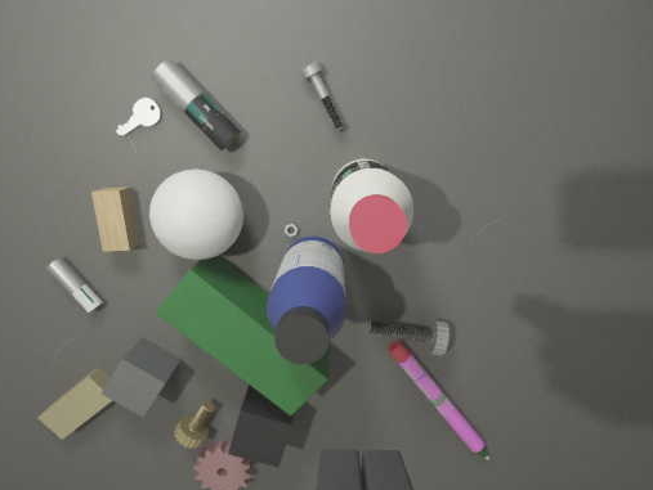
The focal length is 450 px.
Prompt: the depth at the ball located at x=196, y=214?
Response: 0.302 m.

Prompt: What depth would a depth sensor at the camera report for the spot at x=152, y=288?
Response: 0.386 m.

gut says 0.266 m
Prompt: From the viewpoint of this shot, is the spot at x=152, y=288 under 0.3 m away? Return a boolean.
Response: False

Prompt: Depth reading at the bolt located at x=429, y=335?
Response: 0.372 m.

